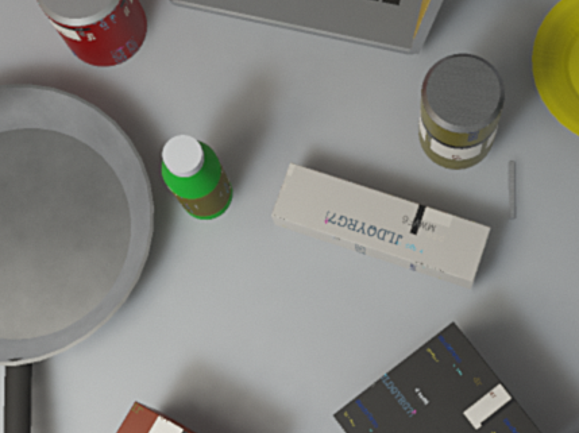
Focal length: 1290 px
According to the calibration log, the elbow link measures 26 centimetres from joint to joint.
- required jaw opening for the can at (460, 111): 6.2 centimetres
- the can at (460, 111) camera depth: 100.9 centimetres
